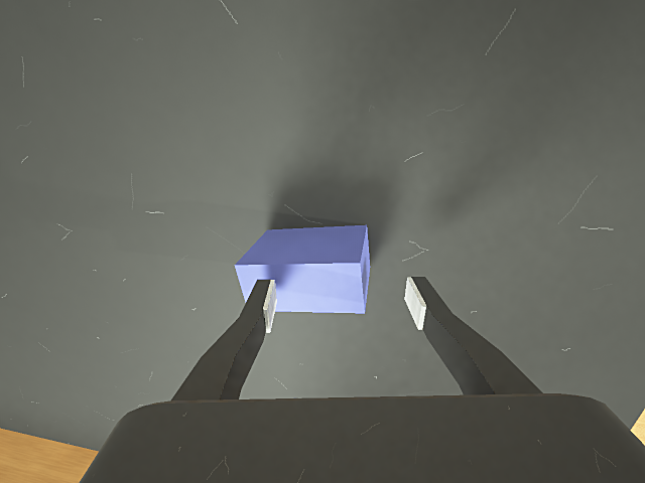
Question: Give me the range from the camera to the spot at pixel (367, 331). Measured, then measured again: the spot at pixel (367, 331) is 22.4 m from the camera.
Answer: It looks closer to 22.4 cm, so I'd double-check that 22.4 m.

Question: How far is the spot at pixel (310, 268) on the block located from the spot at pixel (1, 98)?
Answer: It comes to 24.6 cm.

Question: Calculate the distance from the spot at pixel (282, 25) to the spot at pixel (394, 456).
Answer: 18.1 cm

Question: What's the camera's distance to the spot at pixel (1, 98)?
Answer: It's about 20 cm away.

